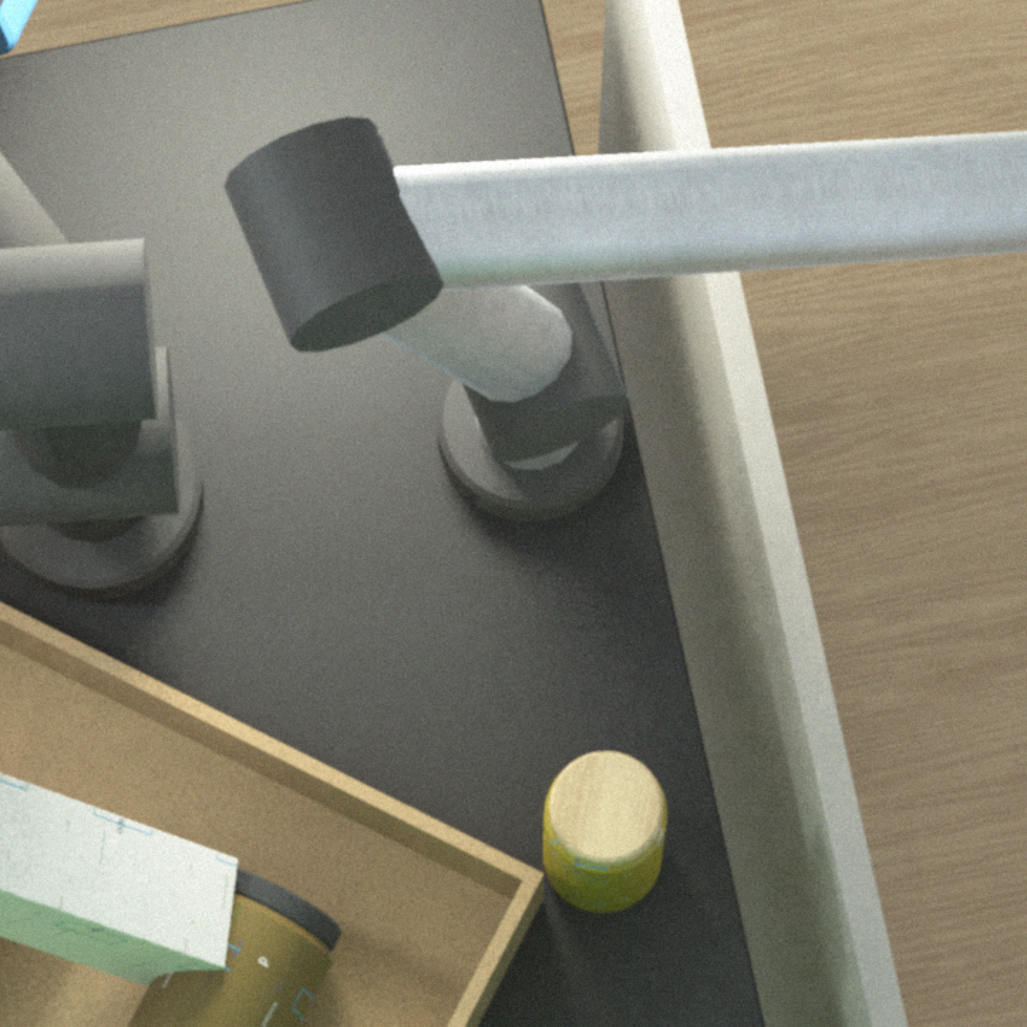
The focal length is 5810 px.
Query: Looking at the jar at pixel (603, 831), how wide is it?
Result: The true width of the jar at pixel (603, 831) is 0.07 m.
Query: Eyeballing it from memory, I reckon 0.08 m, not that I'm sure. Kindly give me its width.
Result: The width of the jar at pixel (603, 831) is 0.07 m.
